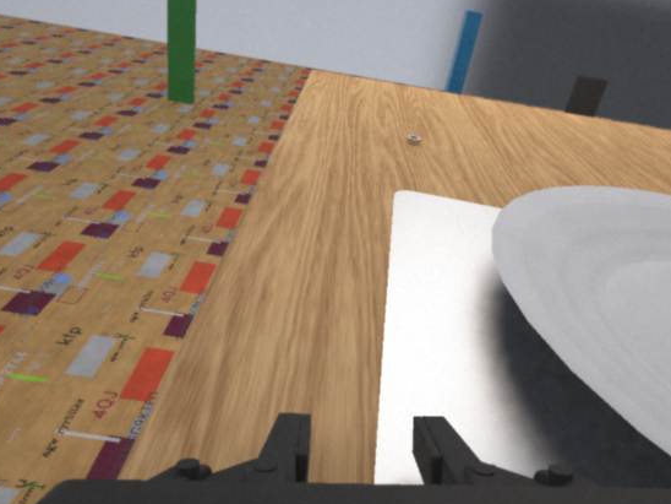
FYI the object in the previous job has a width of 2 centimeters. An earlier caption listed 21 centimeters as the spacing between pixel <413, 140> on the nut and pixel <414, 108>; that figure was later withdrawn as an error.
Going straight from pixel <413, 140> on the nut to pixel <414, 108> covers 12 centimeters.
